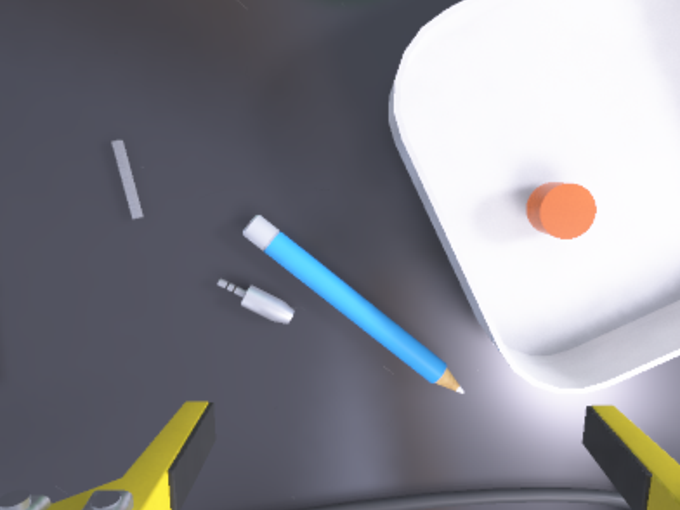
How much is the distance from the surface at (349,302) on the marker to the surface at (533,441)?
11.7 centimetres
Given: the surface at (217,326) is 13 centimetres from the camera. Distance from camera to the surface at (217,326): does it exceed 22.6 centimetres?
No
